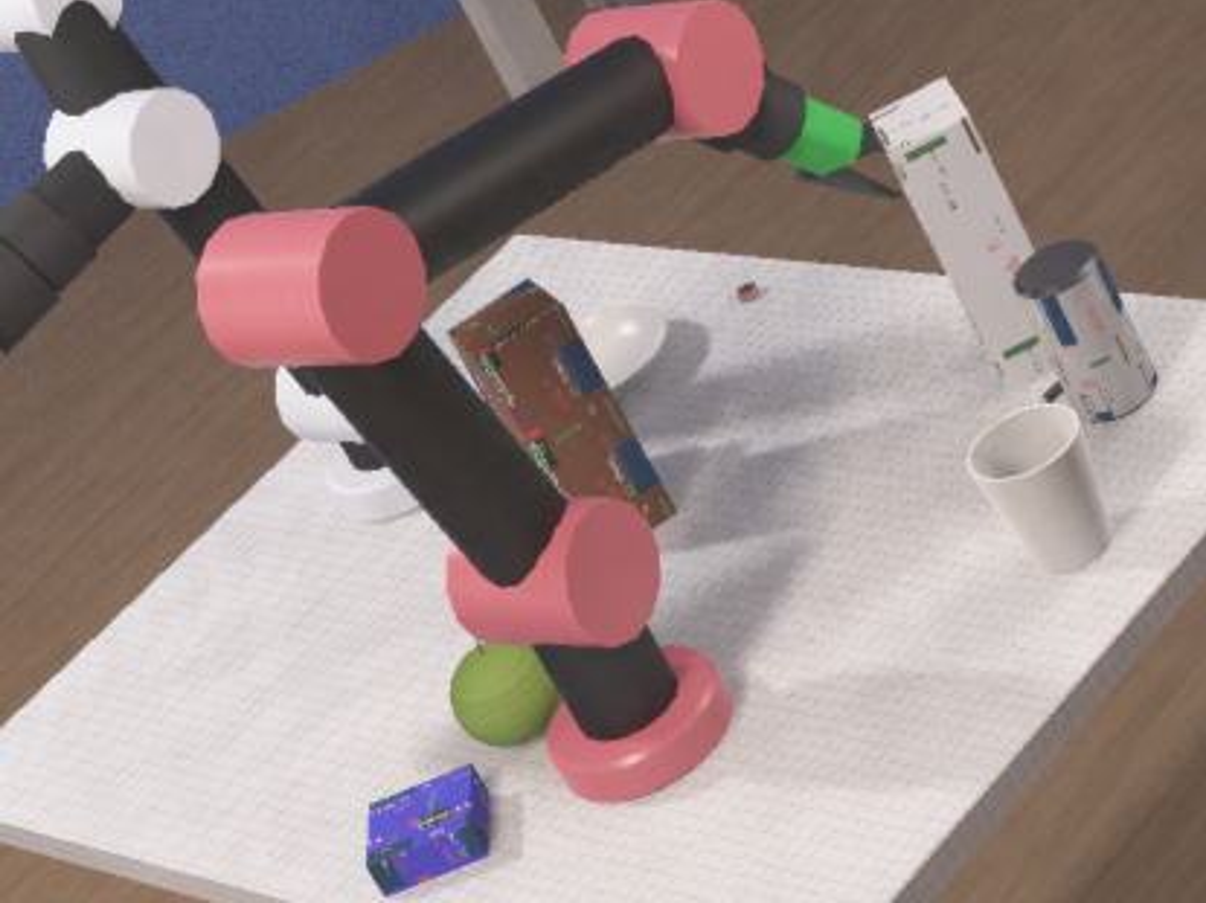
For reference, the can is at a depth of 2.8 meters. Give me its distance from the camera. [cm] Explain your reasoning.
Depth = 280.0 cm (given)
Answer: 280.0 cm
